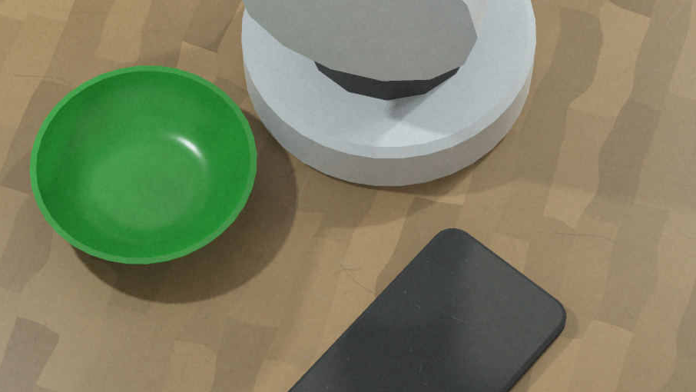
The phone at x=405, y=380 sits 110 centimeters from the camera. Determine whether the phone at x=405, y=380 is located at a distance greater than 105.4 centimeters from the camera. yes
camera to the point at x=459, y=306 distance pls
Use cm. 111.9
